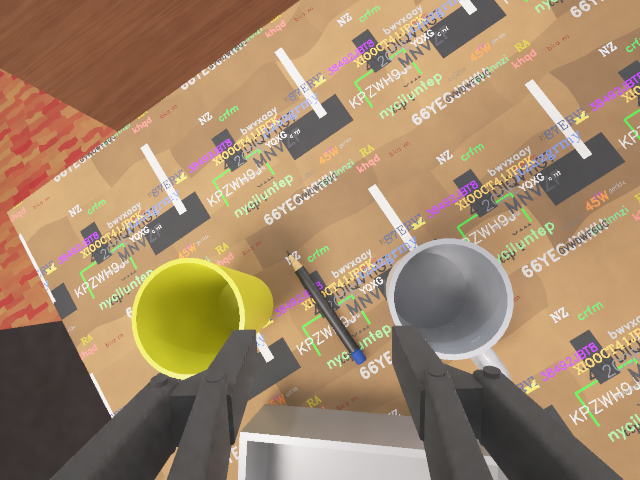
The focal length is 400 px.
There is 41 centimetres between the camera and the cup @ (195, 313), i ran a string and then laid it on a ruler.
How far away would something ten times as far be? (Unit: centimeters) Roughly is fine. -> 410 centimetres.
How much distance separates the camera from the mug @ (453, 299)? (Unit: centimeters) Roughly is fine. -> 42 centimetres.
